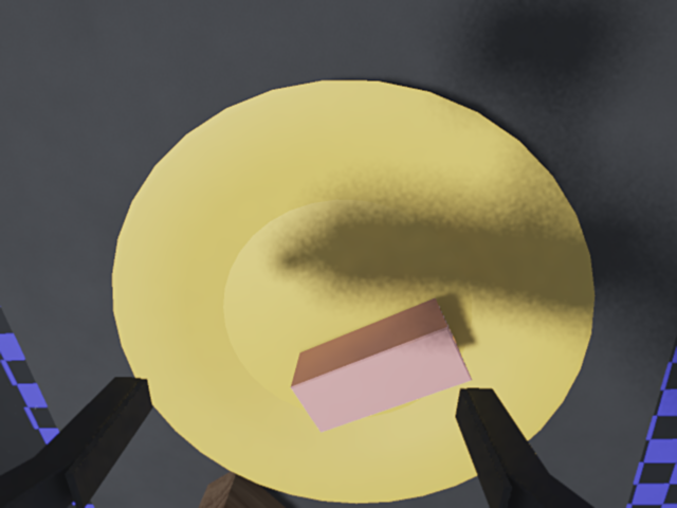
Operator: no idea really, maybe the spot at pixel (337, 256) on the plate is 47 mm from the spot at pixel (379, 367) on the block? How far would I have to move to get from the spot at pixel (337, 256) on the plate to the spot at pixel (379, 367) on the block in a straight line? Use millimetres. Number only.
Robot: 60
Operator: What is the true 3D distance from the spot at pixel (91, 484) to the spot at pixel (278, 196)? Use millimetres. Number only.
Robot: 126
